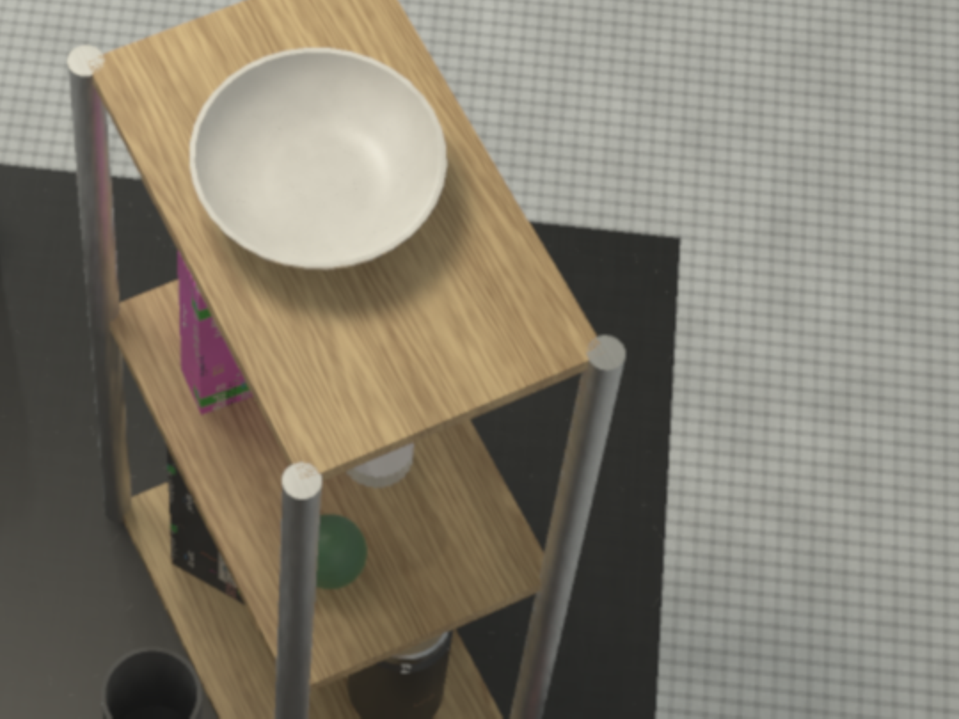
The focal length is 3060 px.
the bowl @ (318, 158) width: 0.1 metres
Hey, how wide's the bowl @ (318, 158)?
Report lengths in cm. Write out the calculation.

Physical size = 10.0 cm, as given
So the width is 10.0 cm.
